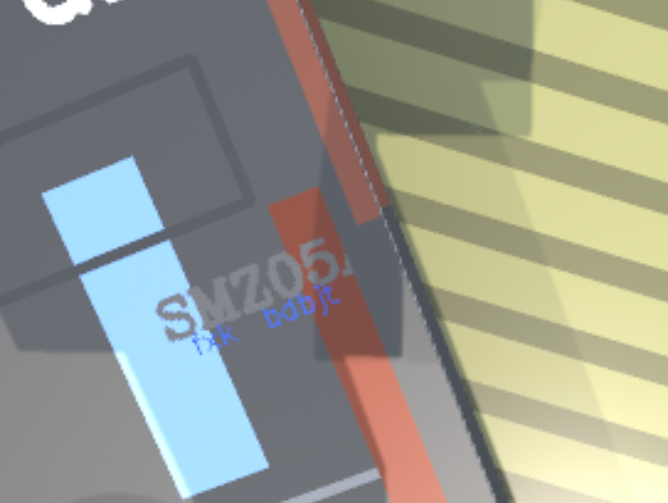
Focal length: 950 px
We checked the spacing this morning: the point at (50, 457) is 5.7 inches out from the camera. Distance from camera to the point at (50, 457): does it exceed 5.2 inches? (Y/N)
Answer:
Y
